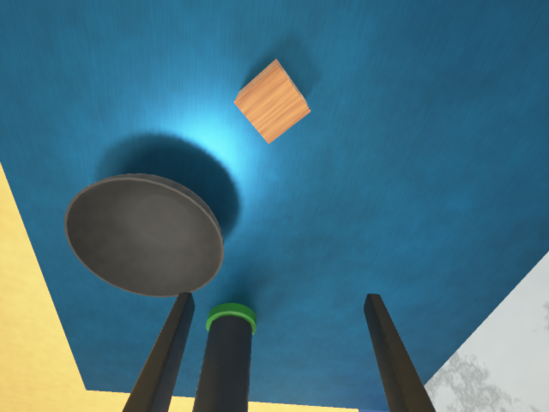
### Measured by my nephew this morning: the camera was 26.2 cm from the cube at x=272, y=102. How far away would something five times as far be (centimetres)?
131 centimetres

